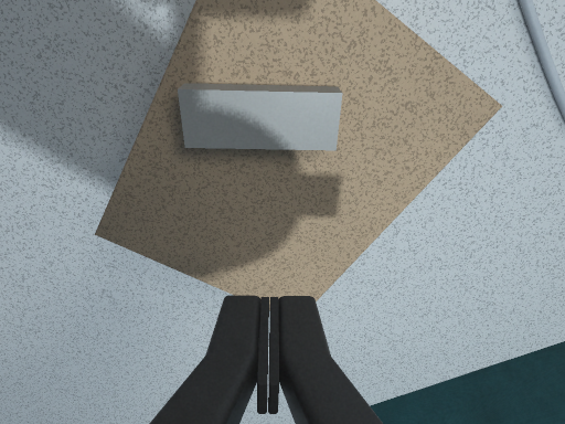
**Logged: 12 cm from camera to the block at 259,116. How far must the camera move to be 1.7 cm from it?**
10.3 cm

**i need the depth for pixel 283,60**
around 12 cm

